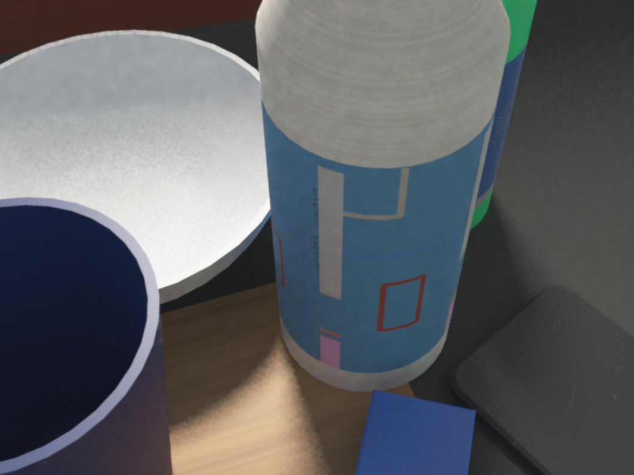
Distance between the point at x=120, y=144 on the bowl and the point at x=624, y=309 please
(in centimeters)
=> It comes to 24.1 centimeters.
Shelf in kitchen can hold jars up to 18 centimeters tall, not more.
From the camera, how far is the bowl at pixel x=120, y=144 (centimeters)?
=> About 39.8 centimeters from the camera.
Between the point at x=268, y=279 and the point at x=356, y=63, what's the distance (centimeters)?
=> I get 17.2 centimeters.
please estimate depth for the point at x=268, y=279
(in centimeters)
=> It's about 35.9 centimeters away.
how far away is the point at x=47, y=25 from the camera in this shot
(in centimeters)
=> Somewhere near 61.9 centimeters.
